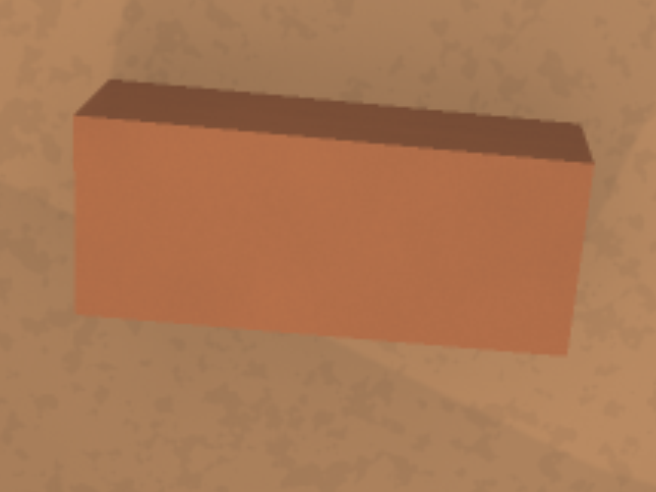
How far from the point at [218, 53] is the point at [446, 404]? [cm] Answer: 7.2
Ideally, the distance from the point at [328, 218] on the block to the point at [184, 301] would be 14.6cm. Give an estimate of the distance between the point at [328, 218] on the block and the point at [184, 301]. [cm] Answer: 2.6
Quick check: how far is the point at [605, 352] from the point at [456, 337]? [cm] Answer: 3.7
